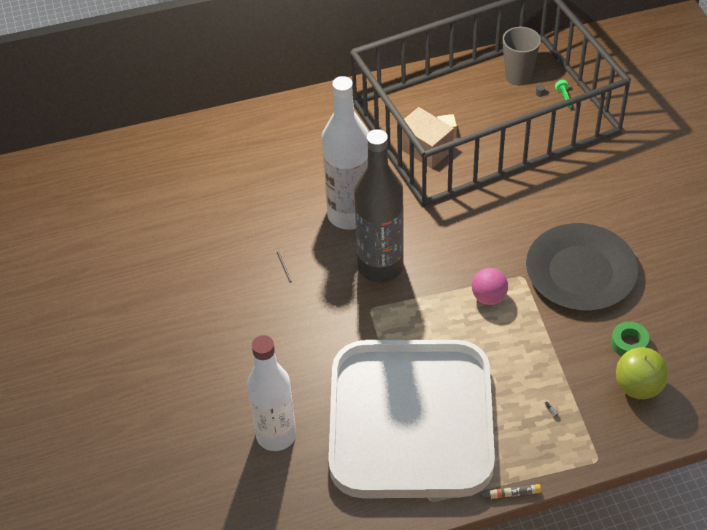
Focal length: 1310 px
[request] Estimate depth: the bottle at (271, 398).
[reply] About 1.83 m
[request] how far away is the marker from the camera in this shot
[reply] About 1.89 m
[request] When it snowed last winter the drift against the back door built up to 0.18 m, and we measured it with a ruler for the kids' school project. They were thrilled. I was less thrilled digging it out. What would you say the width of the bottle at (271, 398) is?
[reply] About 0.06 m
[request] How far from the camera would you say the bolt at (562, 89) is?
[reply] About 2.42 m
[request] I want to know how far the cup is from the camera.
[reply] About 2.37 m
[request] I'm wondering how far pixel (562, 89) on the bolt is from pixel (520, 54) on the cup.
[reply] About 0.11 m
